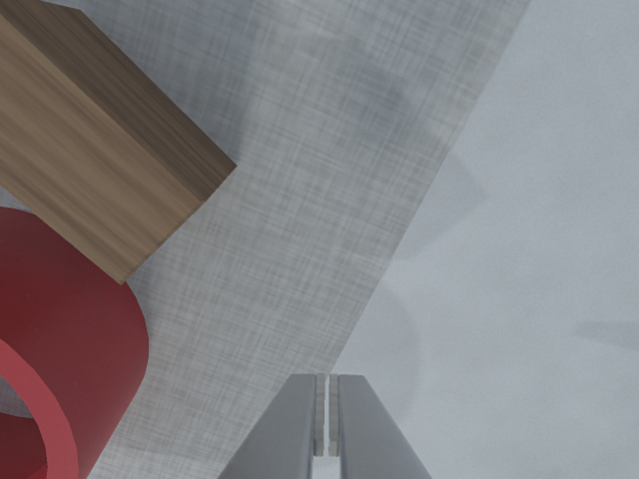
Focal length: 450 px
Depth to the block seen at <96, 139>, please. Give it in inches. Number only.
3.6
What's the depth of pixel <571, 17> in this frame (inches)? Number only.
4.6
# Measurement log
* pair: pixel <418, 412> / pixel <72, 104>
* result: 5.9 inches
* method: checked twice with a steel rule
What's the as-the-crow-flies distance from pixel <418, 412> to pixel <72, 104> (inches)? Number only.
5.9
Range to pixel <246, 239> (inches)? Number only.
5.7
